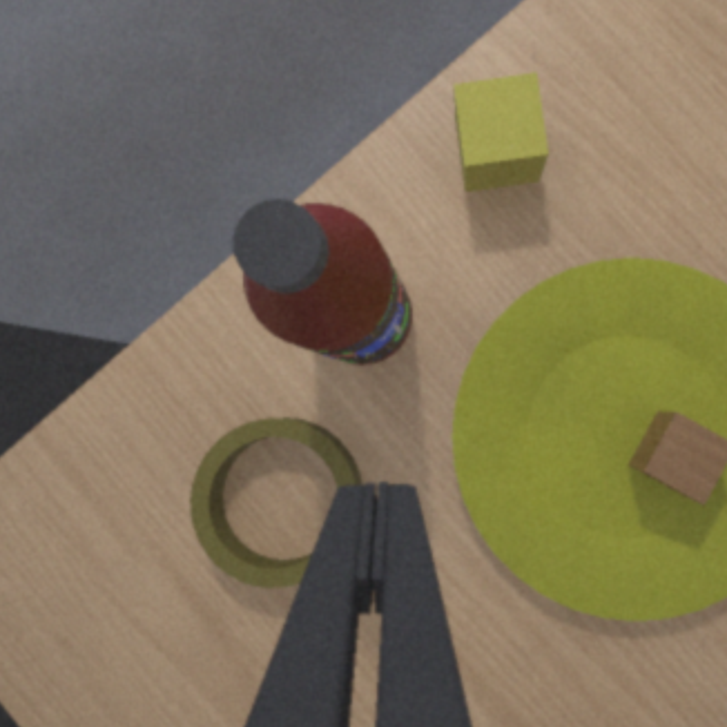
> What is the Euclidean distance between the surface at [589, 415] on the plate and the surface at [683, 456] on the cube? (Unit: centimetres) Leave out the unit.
6.1
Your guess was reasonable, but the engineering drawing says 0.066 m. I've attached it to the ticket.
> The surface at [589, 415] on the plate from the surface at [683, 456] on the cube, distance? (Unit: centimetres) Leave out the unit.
6.6
